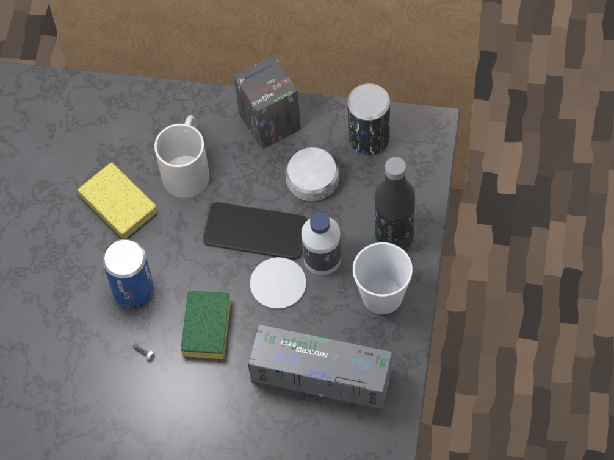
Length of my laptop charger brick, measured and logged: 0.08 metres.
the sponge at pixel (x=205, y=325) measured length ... 0.1 metres.
